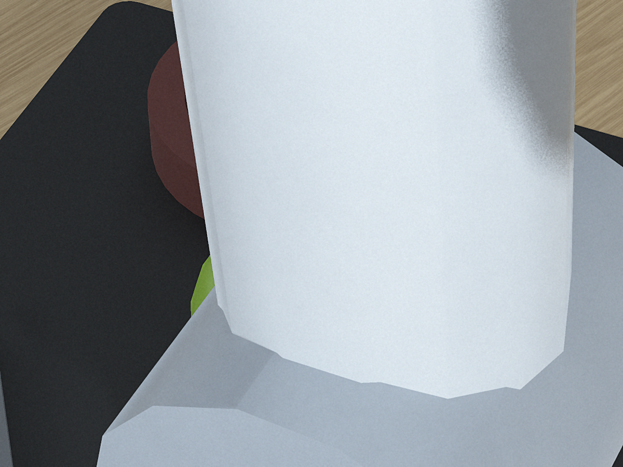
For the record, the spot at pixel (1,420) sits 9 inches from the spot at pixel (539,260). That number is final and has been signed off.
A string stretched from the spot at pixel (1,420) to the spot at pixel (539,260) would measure 9 inches.
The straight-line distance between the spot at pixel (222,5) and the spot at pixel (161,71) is 13 inches.
